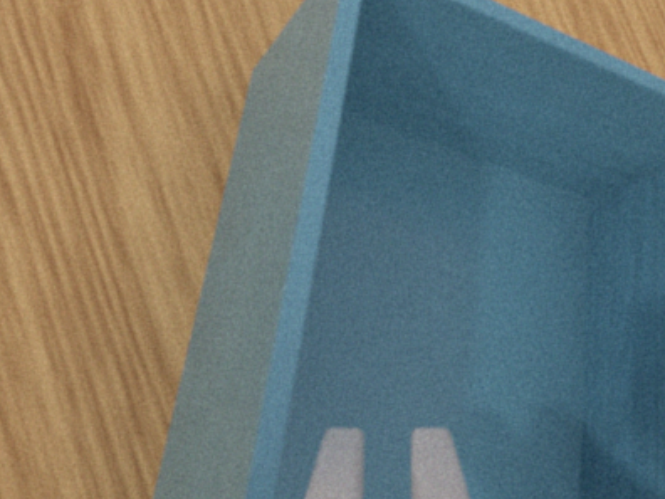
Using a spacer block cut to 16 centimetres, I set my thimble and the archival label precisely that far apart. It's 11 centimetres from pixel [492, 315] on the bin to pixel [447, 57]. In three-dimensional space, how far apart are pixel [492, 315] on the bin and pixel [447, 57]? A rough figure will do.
No need to estimate: it's 11 centimetres.
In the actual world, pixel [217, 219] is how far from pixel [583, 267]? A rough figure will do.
Straight line: 16 centimetres.
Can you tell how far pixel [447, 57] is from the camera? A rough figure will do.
Depth: 23 centimetres.
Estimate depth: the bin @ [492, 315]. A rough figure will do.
29 centimetres.
